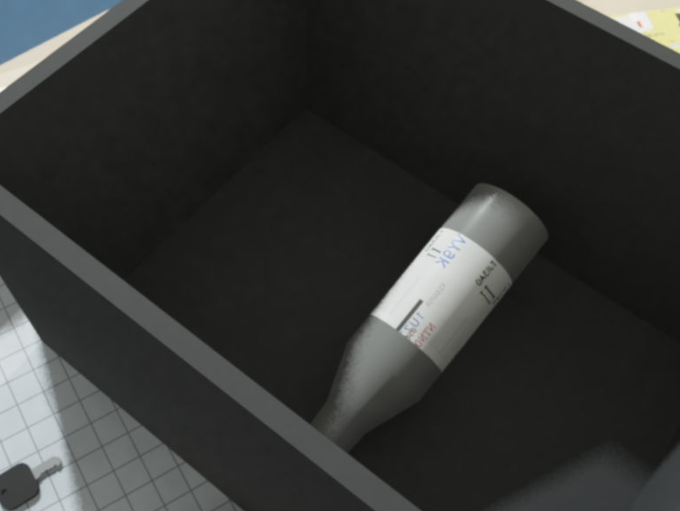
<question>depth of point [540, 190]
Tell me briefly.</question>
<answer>Somewhere near 57.7 centimetres.</answer>
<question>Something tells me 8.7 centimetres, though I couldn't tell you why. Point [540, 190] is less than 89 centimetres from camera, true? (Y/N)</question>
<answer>Y</answer>
